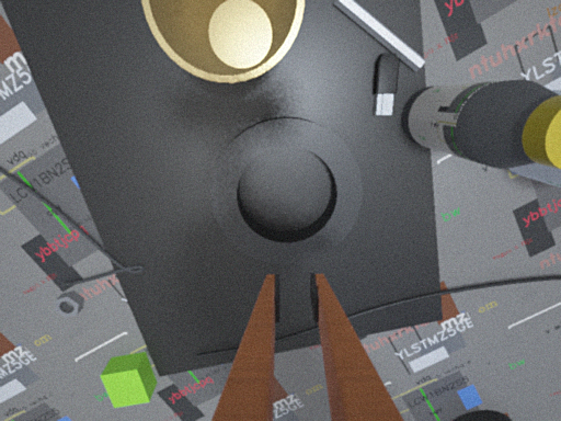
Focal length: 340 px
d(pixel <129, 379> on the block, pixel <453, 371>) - 31.8 centimeters
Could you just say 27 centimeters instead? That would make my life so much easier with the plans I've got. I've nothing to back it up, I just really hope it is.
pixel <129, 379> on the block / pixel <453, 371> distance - 31.8 centimeters
